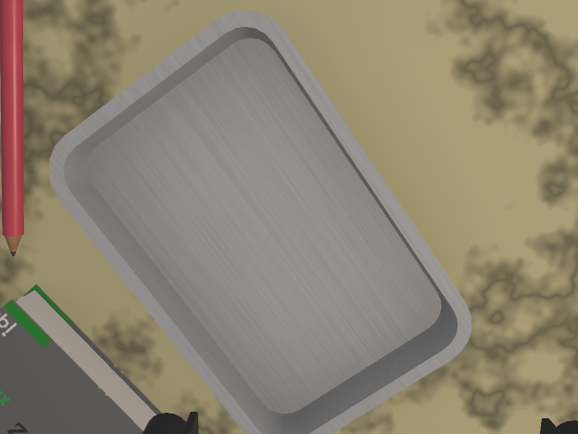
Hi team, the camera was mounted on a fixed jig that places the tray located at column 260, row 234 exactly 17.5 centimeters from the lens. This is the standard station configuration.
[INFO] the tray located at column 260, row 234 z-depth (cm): 17.5
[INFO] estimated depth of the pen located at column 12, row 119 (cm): 16.4
